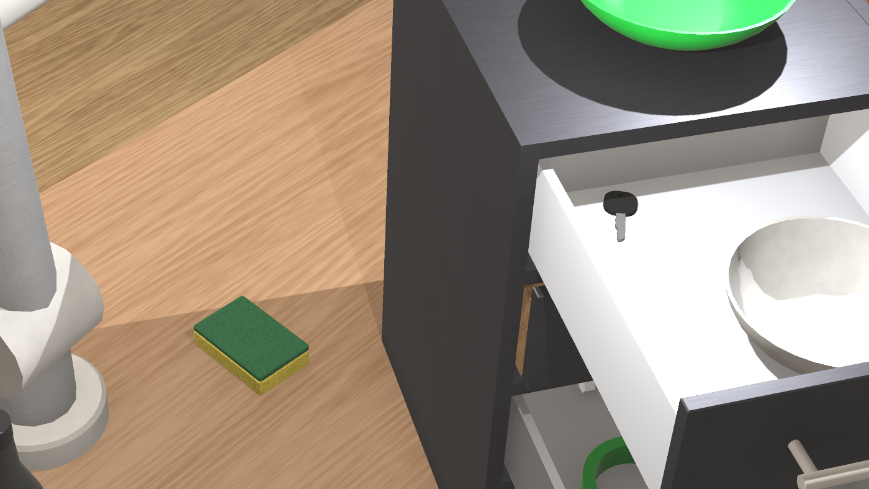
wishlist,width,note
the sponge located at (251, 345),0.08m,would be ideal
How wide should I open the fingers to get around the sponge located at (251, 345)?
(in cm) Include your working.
Distance from the camera ≈ 158.8 cm
Endpoints: (229, 371), (272, 318)
Apparent size = √((272 - 229)² + (371 - 318)²) = 68 px
Focal length ≈ 1580 px
Physical size = distance from the camera · apparent size / focal length = 158.8 · 68 / 1580 = 6.8 cm
